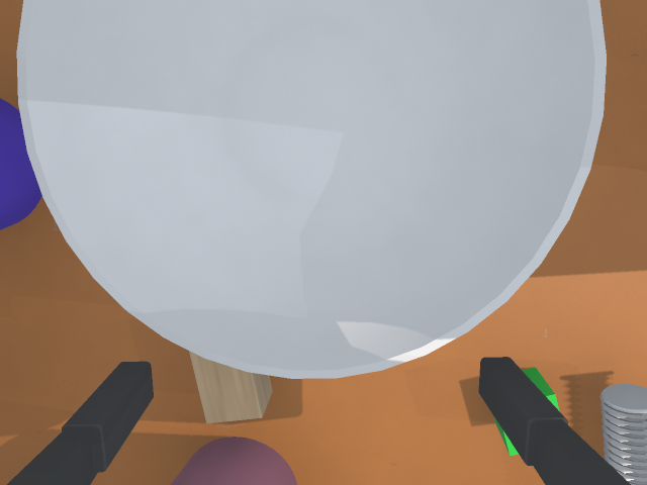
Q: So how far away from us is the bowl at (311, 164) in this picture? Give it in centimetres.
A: 18.4 cm
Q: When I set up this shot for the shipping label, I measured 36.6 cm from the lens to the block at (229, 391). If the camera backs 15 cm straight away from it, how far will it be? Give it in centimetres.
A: 51.6 cm
